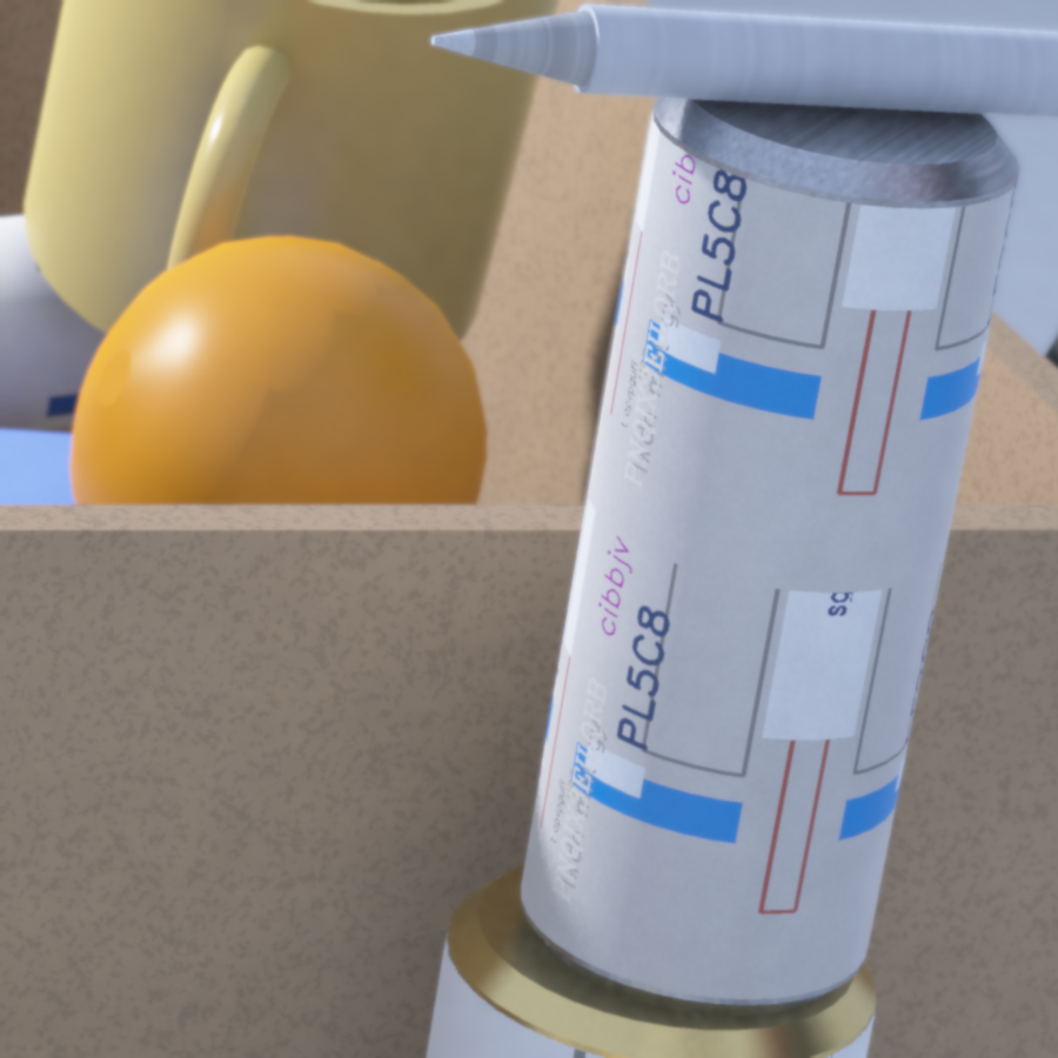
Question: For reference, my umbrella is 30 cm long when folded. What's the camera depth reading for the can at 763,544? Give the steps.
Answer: Physical size ≈ 5.2 cm
Endpoints: (584, 521), (938, 580)
Size in pixels = √((938 − 584)² + (580 − 521)²) = 359 px
Focal length ≈ 5380 px
Depth = focal length × physical size / size in pixels = 5380 × 5.2 / 359 = 77.9 cm
